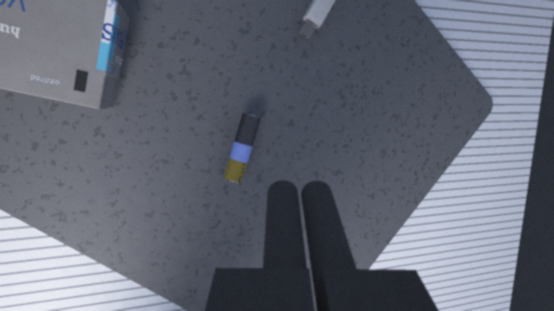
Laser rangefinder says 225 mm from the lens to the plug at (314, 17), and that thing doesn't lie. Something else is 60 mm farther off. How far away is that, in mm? 285 mm
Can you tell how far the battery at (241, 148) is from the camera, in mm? ~223 mm
